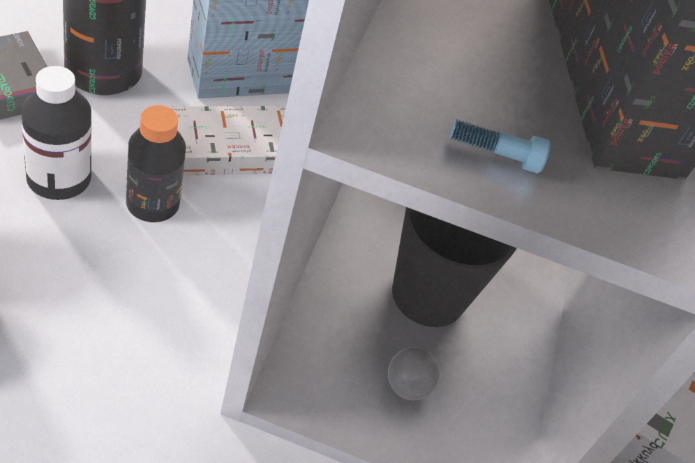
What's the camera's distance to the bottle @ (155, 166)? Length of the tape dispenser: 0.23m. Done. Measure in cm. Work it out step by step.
Physical span ~ 4.5 cm
Edges: (128, 162), (183, 165)
Span in pixels = sqrt((183 - 128)**2 + (165 - 162)**2) = 55 px
Focal length ~ 940 px
Depth = focal length * physical span / span in pixels = 940 * 4.5 / 55 = 76.9 cm
